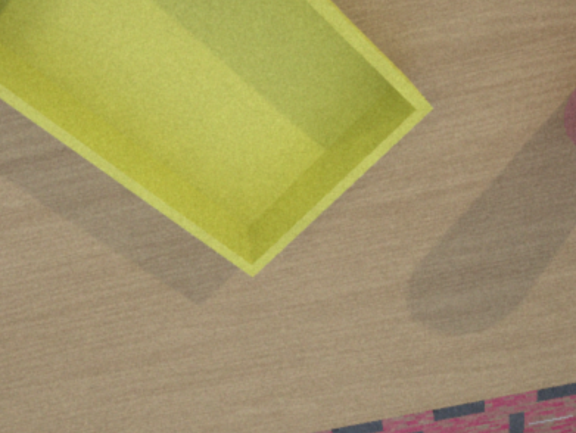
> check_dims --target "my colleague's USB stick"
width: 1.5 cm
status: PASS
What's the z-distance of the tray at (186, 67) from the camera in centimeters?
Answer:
37.3
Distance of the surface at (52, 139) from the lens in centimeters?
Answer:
38.7
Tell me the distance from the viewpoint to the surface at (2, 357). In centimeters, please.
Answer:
46.7
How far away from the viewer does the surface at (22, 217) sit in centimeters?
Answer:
41.1
